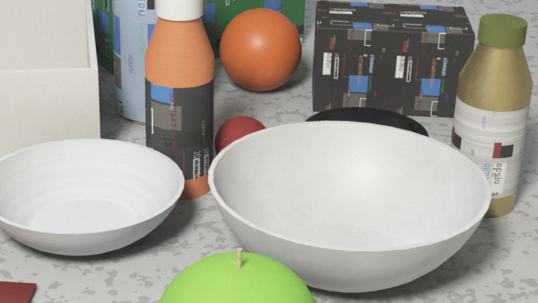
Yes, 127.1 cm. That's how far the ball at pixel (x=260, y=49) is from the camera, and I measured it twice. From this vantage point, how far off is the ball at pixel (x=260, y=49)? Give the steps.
Depth = 127.1 cm, as given
No estimate is needed, so the answer is 127.1 cm.
